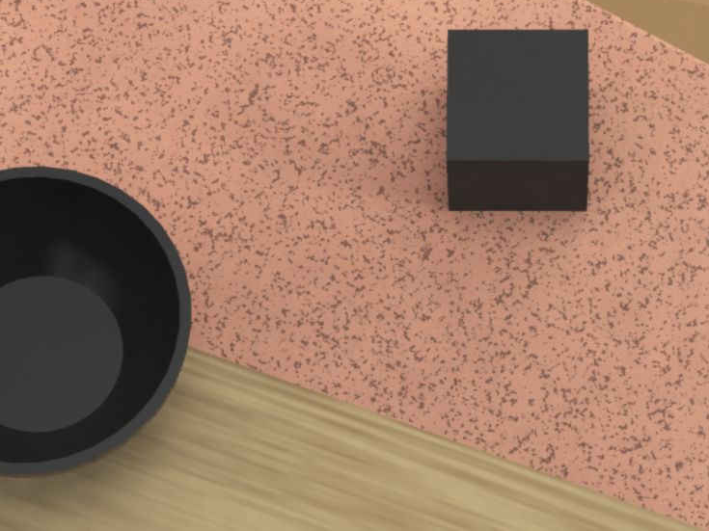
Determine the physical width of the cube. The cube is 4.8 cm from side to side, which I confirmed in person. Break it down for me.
Actual size = 4.8 cm, as given
So the width is 4.8 cm.
